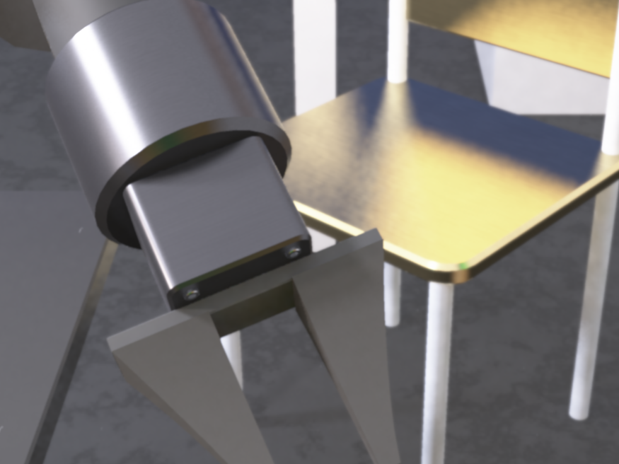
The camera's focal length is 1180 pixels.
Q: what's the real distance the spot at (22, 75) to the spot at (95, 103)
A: Roughly 280.3 cm.
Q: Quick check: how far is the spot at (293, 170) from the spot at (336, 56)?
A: Roughly 162.7 cm.
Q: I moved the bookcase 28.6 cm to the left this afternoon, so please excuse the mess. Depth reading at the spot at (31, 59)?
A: Roughly 317.4 cm.
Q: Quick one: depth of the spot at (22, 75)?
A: Roughly 307.6 cm.
